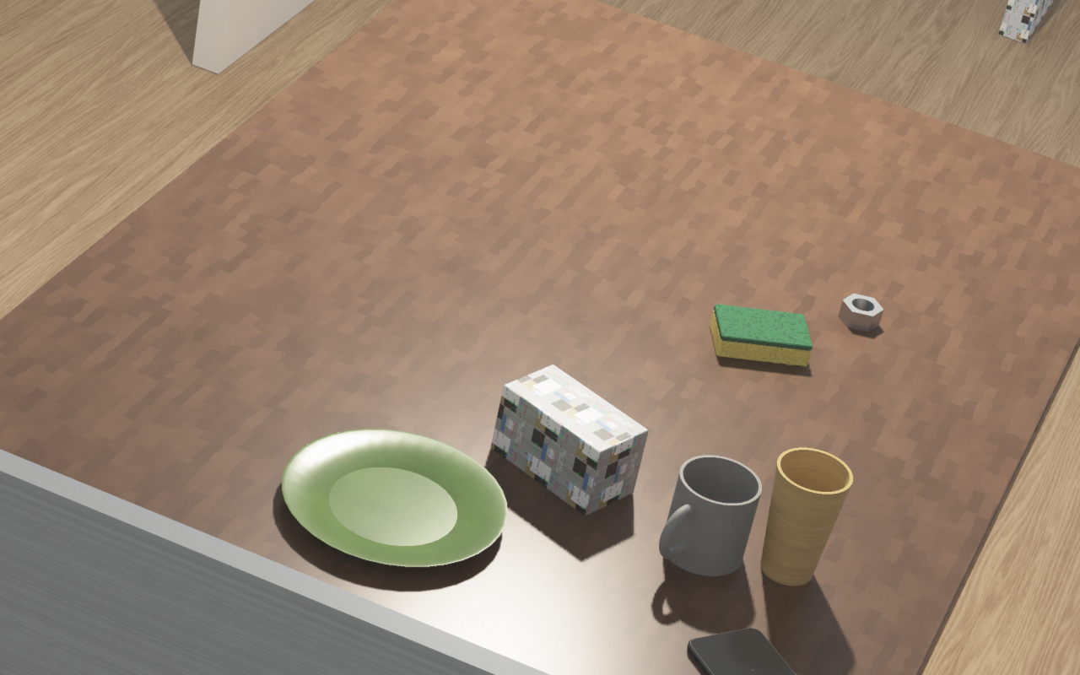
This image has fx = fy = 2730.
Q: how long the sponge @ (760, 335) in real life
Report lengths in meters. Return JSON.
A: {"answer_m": 0.1}
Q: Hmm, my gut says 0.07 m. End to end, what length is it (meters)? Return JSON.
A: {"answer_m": 0.1}
